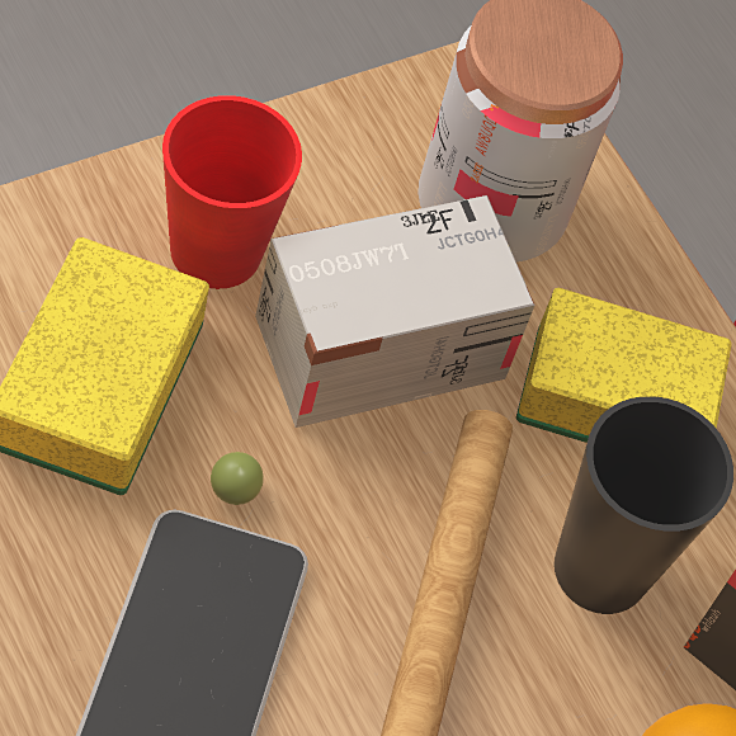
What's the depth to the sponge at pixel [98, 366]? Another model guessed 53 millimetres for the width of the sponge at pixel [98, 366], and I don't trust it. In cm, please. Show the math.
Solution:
Physical size ≈ 7.4 cm
Edges: (28, 333), (169, 397)
Size in the image = √((169 − 28)² + (397 − 333)²) = 155 px
Focal length ≈ 2120 px
Distance from the camera = focal length × physical size / size in the image = 2120 × 7.4 / 155 = 101.2 cm
